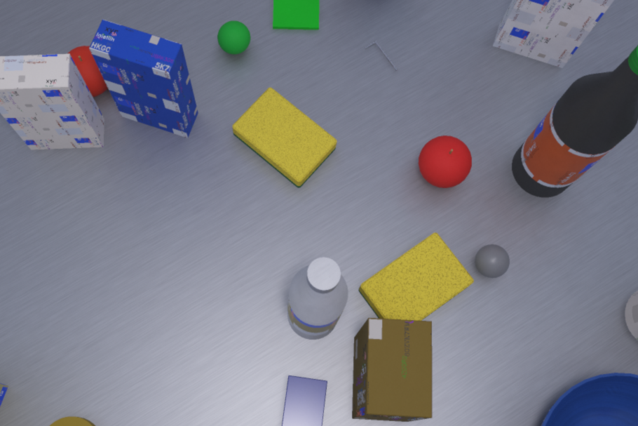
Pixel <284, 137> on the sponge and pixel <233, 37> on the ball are 0.15 m apart.
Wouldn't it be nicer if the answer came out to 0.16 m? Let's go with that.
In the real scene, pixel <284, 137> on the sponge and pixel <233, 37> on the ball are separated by 0.15 m, point to point.
